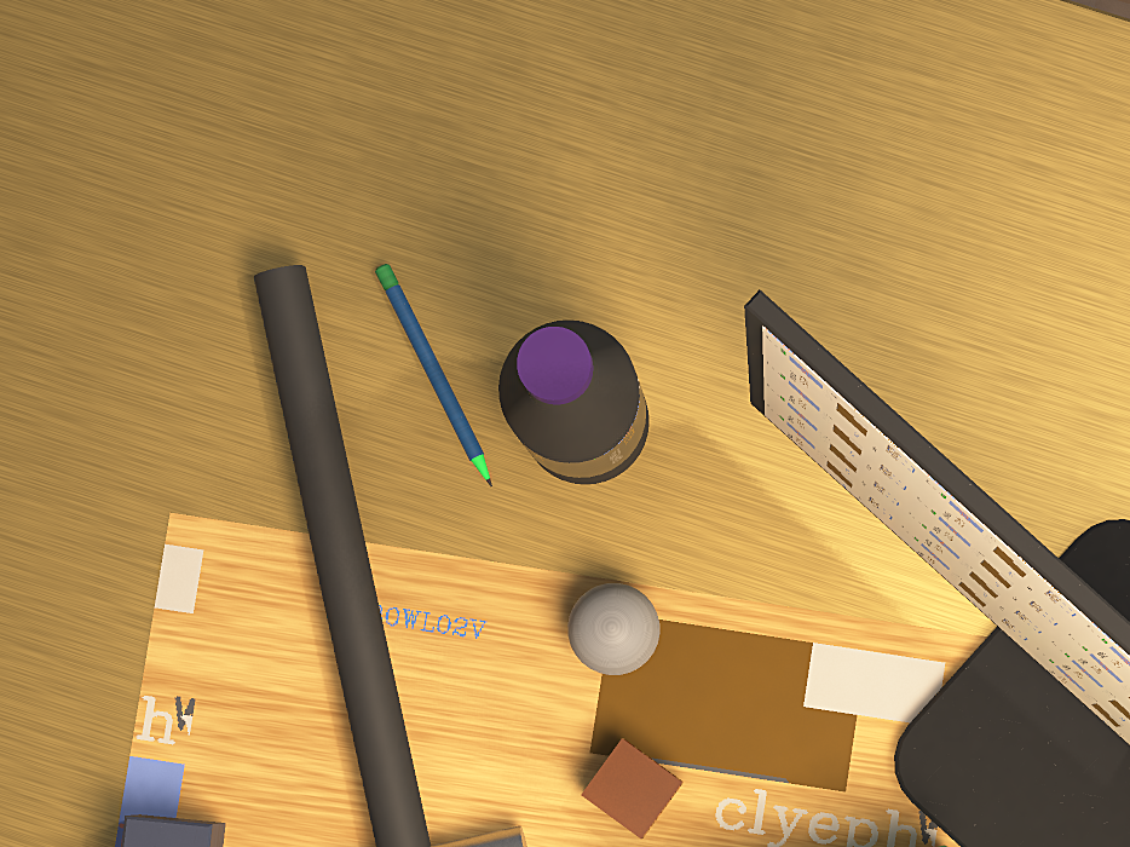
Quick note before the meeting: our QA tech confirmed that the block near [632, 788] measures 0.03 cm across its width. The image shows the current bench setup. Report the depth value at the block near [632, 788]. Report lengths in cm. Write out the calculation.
0.03 cm can't be right, so I'll go by the picture.
True size ≈ 3.5 cm
Edge pixels: (601, 766), (662, 810)
Apparent size = √((662 − 601)² + (810 − 766)²) = 75 px
Focal length ≈ 3380 px
Depth = focal length × true size ÷ apparent size = 3380 × 3.5 ÷ 75 = 157.7 cm
